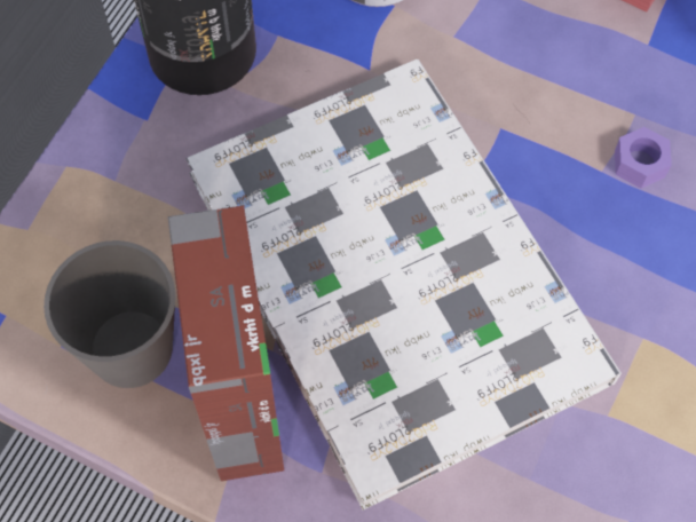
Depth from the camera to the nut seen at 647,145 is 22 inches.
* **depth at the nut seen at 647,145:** 22 inches
